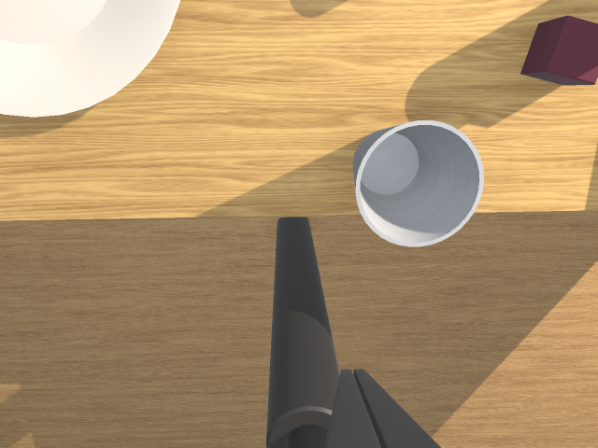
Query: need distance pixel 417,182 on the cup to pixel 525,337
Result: 1163 millimetres
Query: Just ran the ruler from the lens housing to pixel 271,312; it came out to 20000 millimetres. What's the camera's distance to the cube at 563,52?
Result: 325 millimetres
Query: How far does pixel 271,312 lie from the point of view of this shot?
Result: 20000 millimetres can't be right. It looks like about 1256 millimetres.
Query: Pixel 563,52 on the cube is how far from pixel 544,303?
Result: 1149 millimetres
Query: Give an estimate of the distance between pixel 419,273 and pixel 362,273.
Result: 164 millimetres
